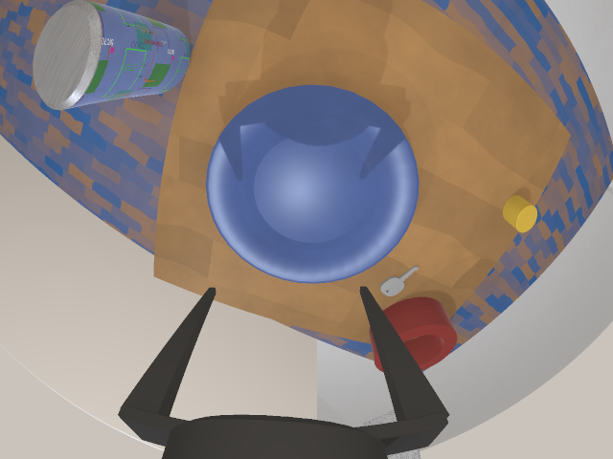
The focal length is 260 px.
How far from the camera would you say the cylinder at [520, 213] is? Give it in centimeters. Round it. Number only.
22
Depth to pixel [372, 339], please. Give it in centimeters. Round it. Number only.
32
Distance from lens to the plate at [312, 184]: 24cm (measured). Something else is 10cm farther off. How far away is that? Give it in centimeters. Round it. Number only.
34
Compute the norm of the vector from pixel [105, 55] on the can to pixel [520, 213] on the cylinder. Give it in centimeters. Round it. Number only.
37
